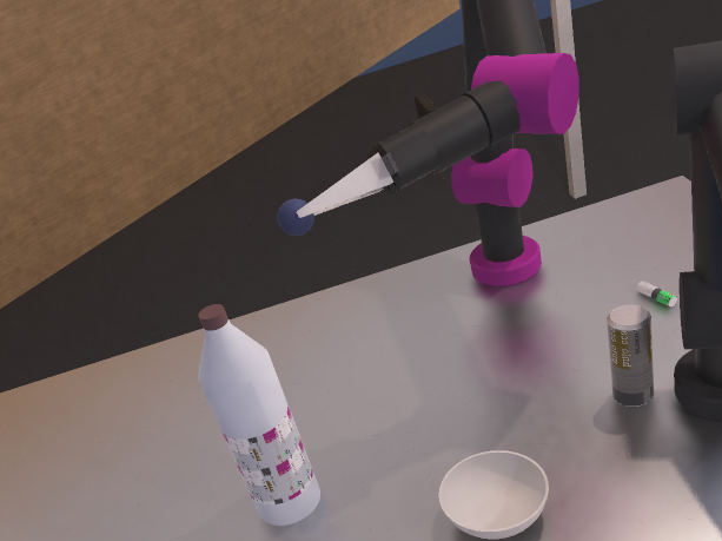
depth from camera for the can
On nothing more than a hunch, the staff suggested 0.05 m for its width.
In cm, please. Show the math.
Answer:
Actual size ≈ 5.0 cm
Edge pixels: (611, 356), (652, 354)
Size in the image = √((652 − 611)² + (356 − 354)²) = 41 px
Focal length ≈ 820 px
Distance from the camera = focal length × actual size / size in the image = 820 × 5.0 / 41 = 100.0 cm
